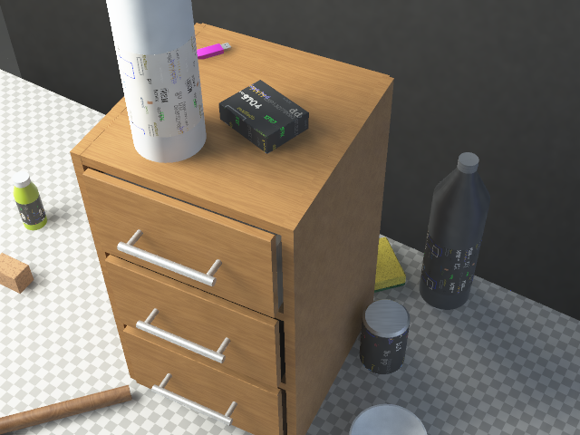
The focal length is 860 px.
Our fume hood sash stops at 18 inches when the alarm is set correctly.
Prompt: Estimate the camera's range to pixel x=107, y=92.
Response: It's 91.7 inches away.

